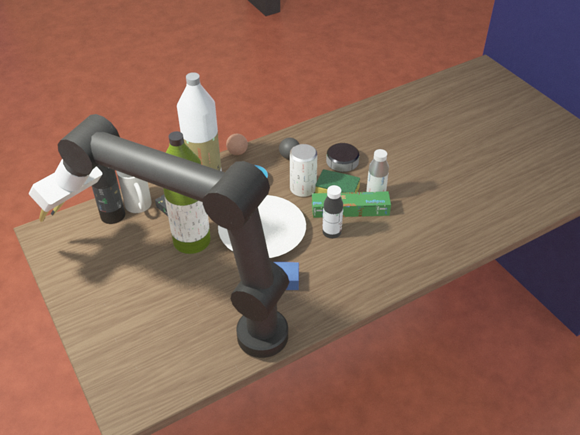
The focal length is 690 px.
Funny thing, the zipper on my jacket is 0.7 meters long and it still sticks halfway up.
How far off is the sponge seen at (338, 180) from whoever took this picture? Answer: Around 1.72 meters.
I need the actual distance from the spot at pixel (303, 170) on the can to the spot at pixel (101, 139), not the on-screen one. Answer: Around 0.53 meters.
